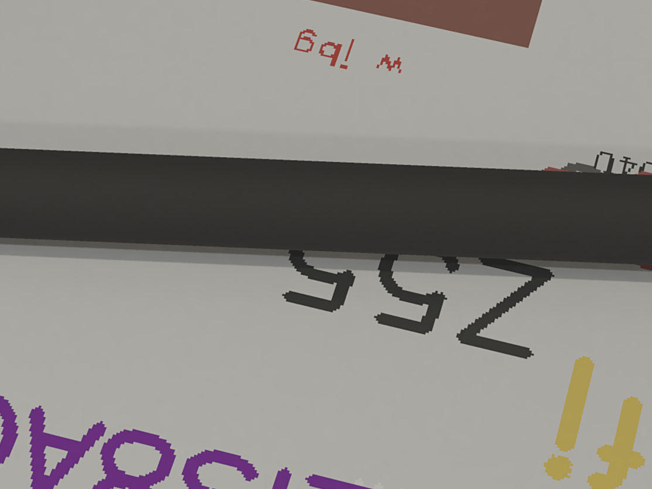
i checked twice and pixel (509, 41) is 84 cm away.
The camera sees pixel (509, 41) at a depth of 84 cm.
